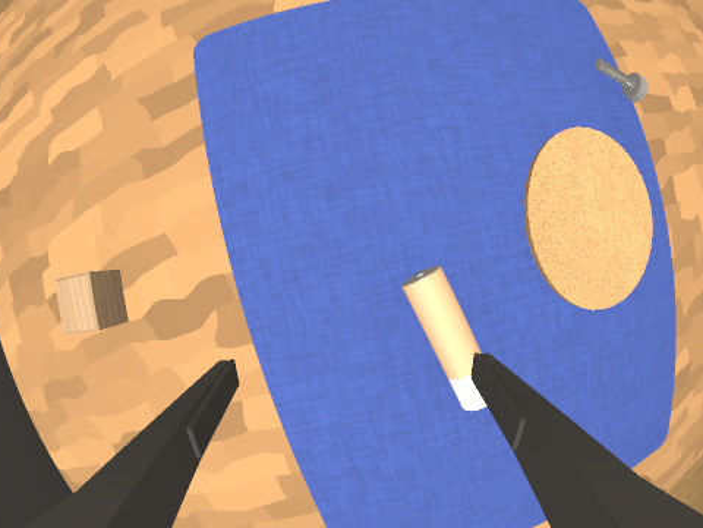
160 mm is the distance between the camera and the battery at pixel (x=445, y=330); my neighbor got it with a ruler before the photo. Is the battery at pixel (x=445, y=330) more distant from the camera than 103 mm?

yep

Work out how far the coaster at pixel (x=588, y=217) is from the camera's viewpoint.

about 179 mm

